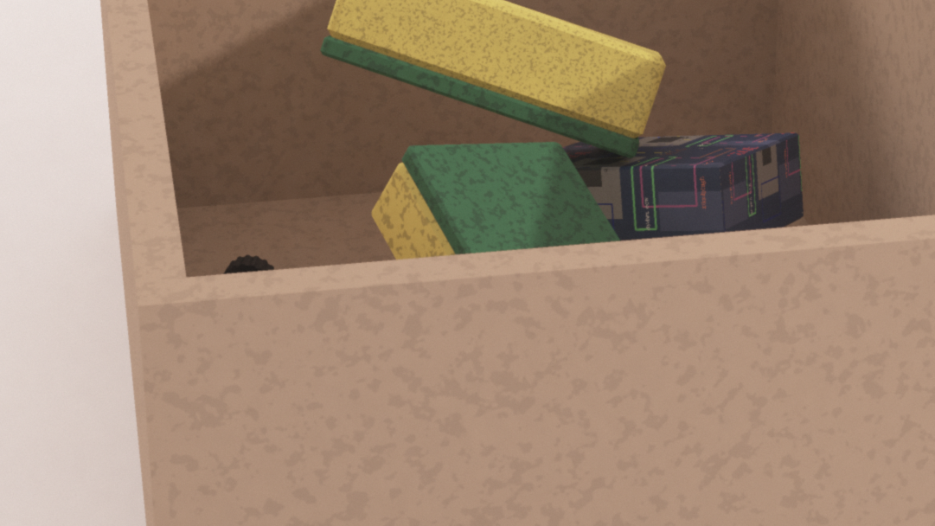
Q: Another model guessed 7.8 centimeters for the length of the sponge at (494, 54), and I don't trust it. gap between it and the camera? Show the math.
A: Actual span ≈ 10.0 cm
Edges: (335, 1), (651, 107)
Span in pixels = √((651 − 335)² + (107 − 1)²) = 333 px
Focal length ≈ 2510 px
Distance = focal length × actual span ÷ span in pixels = 2510 × 10.0 ÷ 333 = 75.4 cm
